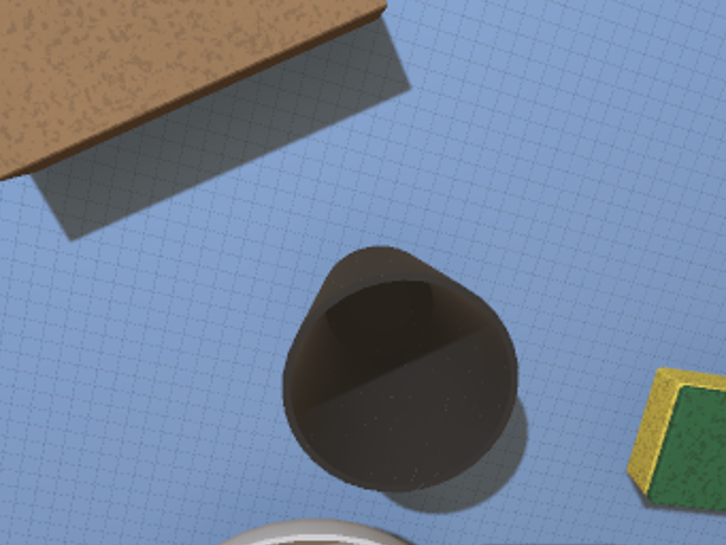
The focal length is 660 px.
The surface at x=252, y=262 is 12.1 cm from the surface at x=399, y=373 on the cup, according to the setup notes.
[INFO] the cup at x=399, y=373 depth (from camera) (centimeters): 43.2
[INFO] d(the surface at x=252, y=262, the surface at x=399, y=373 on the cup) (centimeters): 12.1
